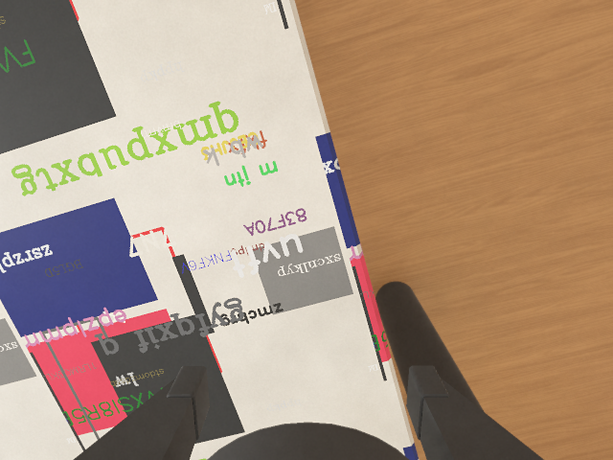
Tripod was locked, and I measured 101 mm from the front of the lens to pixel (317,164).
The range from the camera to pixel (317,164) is 101 mm.
